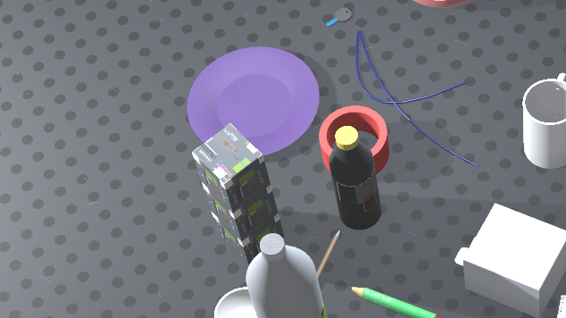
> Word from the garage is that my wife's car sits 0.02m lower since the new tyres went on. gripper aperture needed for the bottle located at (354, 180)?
0.06m.
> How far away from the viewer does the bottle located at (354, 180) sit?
2.34m.
